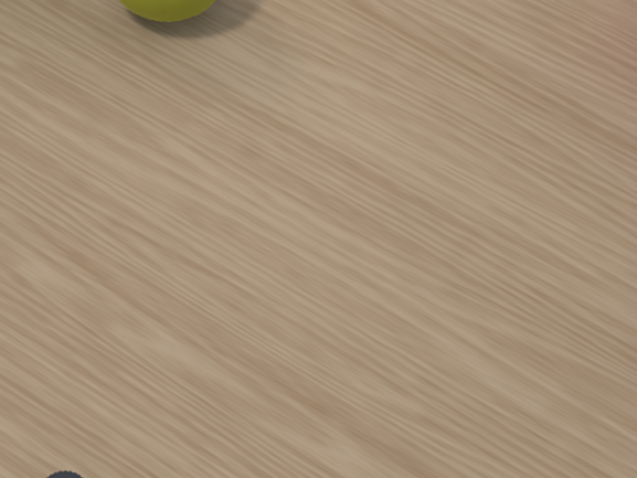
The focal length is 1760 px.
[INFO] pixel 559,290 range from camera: 890 mm.
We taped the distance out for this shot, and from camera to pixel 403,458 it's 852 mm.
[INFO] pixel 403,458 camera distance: 852 mm.
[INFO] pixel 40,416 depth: 856 mm.
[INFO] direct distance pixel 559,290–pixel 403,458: 140 mm.
